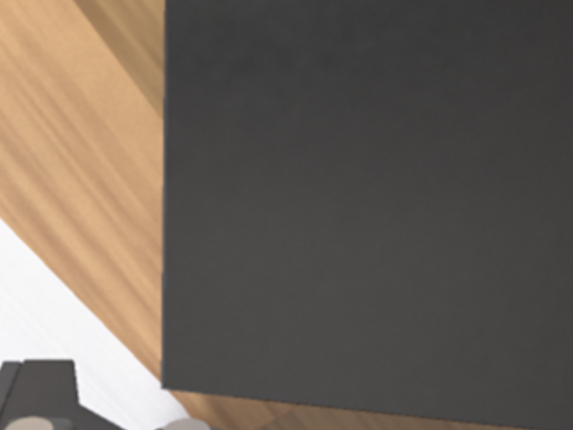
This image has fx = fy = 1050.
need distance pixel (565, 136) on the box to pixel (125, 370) 0.117 m.
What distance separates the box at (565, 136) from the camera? 0.167 m.
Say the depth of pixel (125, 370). 0.237 m.
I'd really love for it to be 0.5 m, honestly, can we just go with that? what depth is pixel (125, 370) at 0.237 m.
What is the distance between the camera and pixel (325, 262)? 0.179 m.
